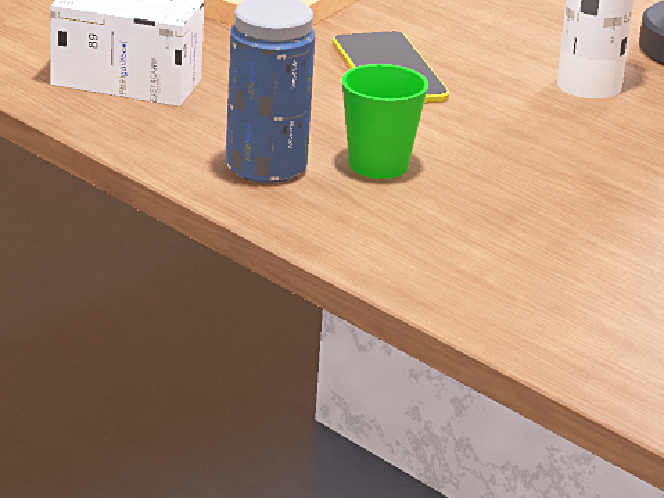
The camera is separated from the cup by 1.94 meters.
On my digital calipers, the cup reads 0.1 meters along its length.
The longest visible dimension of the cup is 0.1 meters.
